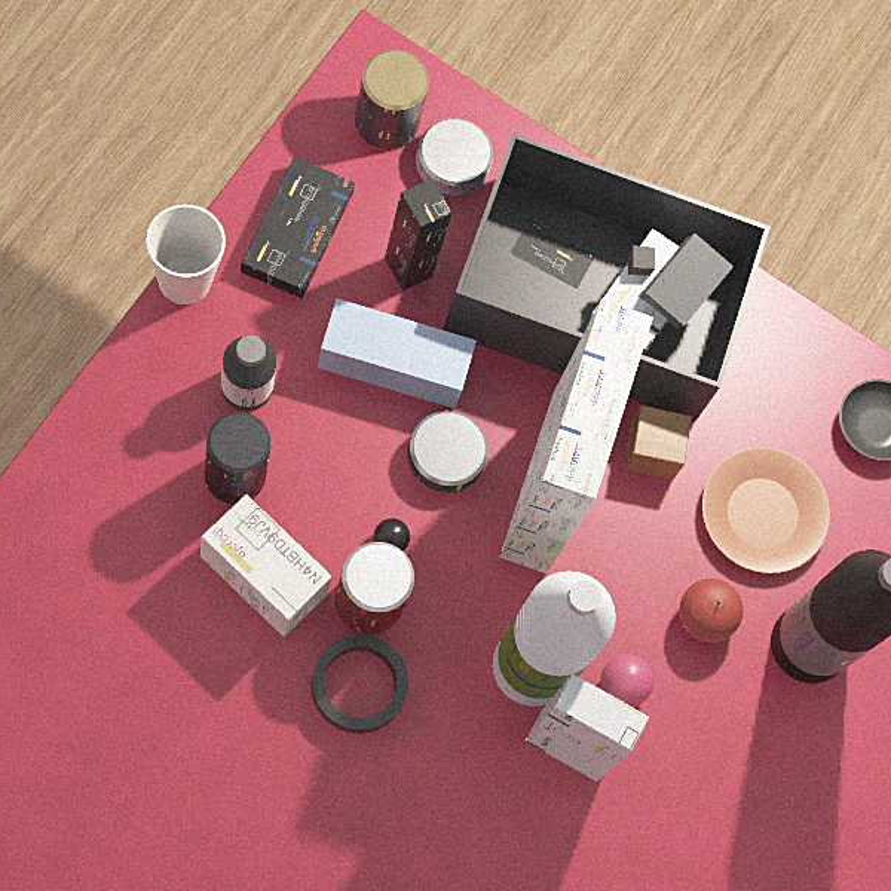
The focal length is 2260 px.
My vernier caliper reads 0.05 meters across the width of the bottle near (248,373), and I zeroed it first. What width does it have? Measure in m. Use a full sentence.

The bottle near (248,373) measures 0.05 meters across.

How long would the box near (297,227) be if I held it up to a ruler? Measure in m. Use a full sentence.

The overall length of the box near (297,227) works out to 0.14 meters.

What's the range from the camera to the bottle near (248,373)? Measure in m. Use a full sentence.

In camera coordinates, the bottle near (248,373) has a depth of 2.17 meters.

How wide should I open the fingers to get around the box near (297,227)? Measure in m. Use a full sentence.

The box near (297,227) measures 0.07 meters across.

